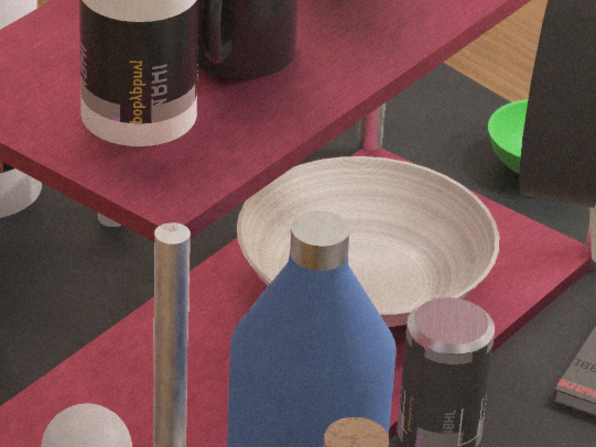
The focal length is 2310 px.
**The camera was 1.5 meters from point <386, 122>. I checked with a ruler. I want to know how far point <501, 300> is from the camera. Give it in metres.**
roughly 1.3 meters

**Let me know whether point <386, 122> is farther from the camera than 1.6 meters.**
no

